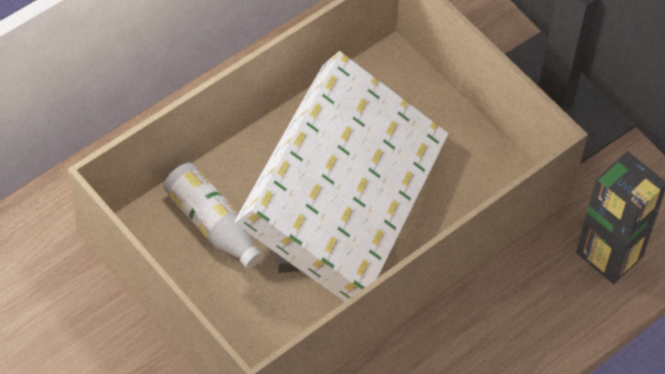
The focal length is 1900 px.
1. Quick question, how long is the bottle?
18cm
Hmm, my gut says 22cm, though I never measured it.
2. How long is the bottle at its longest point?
18cm
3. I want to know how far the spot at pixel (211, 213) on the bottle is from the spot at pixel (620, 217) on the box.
58cm
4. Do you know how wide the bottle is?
6cm
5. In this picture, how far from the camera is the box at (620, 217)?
261cm
